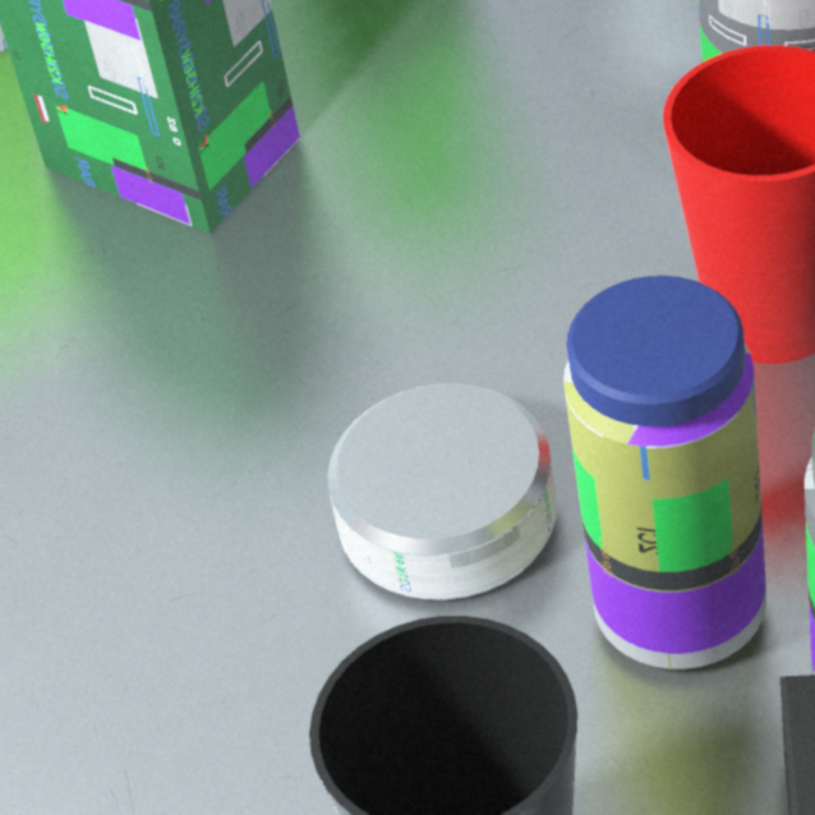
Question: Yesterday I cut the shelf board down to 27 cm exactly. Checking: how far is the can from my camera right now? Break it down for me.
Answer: True span ≈ 8.3 cm
Edge pixels: (333, 507), (552, 476)
Span in the image = sqrt((552 - 333)^2 + (507 - 476)^2) = 221 px
Focal length ≈ 2630 px
Distance = focal length * true span / span in the image = 2630 * 8.3 / 221 = 98.8 cm
